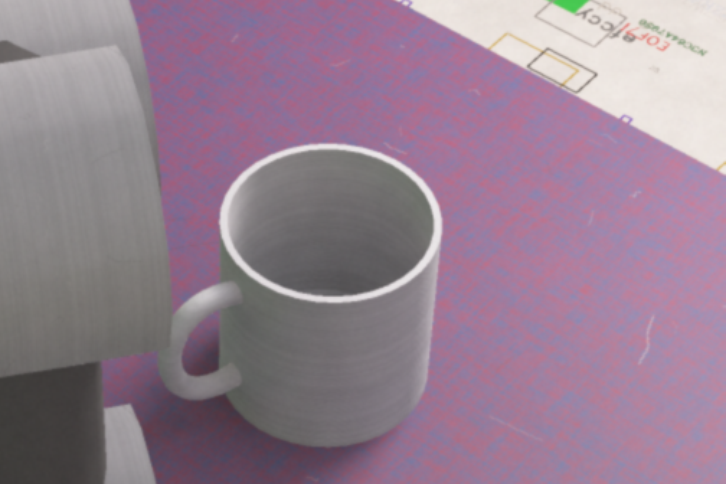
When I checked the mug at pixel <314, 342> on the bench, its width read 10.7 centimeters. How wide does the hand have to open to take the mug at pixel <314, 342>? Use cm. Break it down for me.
Real span ~ 10.7 cm (your figure)
There's nothing to calculate: the width is 10.7 cm.
